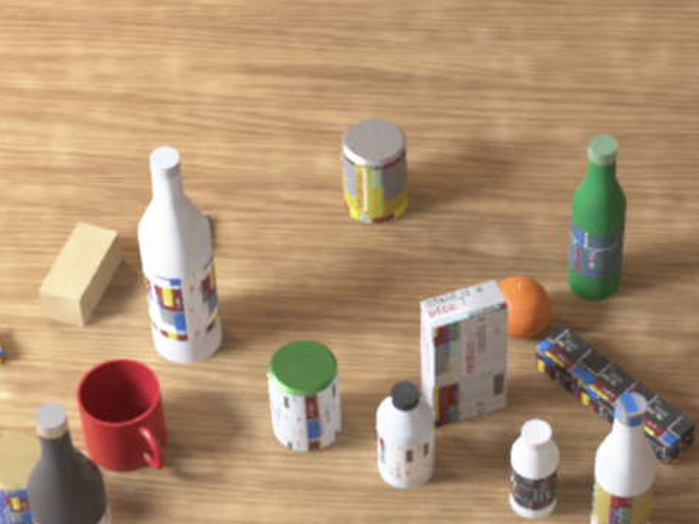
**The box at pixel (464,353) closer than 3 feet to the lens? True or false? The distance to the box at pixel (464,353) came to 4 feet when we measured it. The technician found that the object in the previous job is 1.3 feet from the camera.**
false

